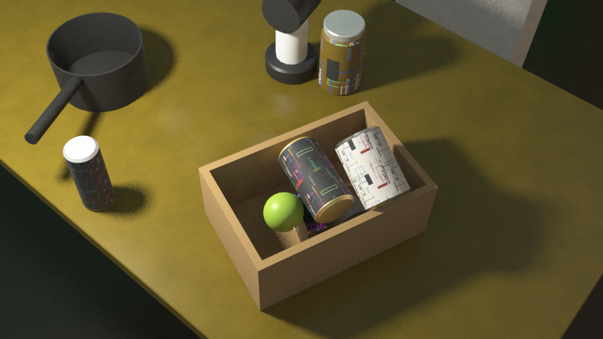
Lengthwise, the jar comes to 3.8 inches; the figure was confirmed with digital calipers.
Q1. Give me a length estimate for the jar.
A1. 3.8 inches

